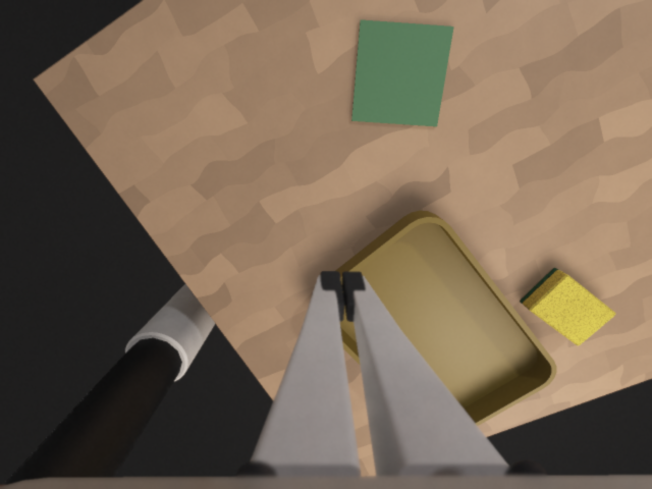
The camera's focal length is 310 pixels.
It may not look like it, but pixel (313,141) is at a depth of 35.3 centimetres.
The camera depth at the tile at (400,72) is 32.7 centimetres.
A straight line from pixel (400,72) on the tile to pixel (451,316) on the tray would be 30.7 centimetres long.
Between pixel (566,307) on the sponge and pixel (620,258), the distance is 9.4 centimetres.
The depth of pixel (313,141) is 35.3 centimetres.
